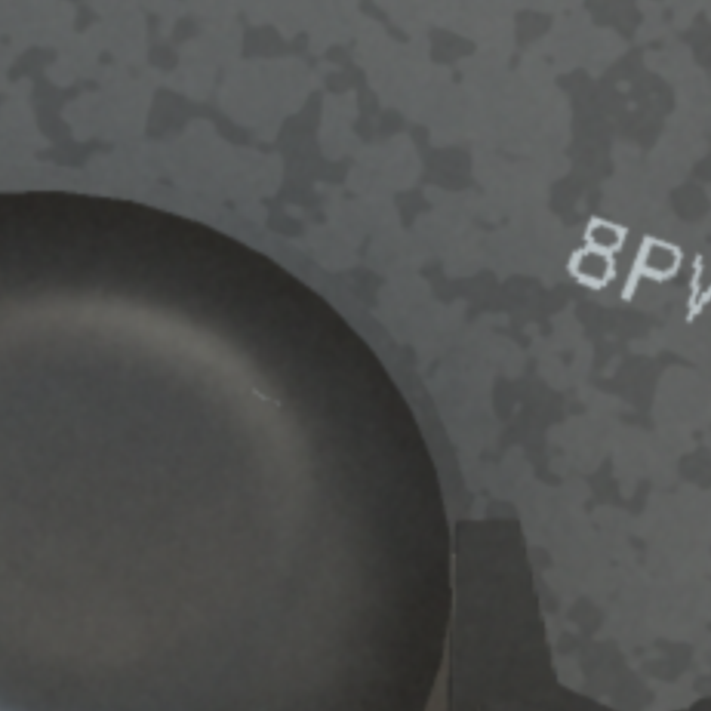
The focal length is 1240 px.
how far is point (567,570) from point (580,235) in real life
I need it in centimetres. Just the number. 5.1
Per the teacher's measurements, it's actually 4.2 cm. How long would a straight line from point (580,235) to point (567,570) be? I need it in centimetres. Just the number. 4.2
